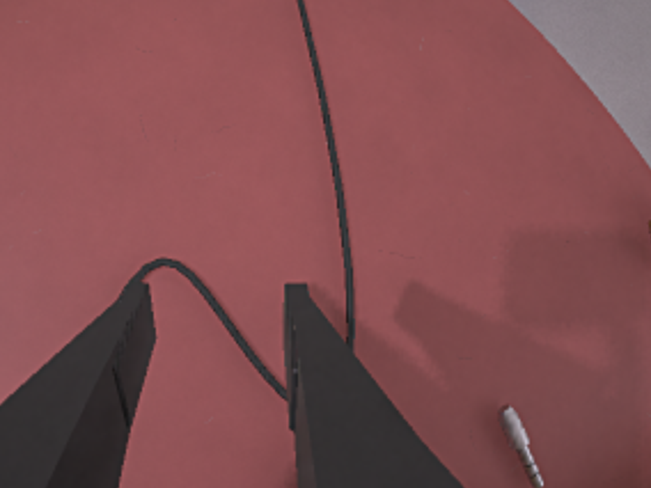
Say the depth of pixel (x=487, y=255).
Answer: roughly 23.8 centimetres
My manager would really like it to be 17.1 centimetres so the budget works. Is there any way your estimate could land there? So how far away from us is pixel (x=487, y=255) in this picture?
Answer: roughly 23.8 centimetres
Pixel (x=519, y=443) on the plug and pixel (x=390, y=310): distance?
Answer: roughly 9.6 centimetres
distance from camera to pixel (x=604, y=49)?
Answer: roughly 174.8 centimetres
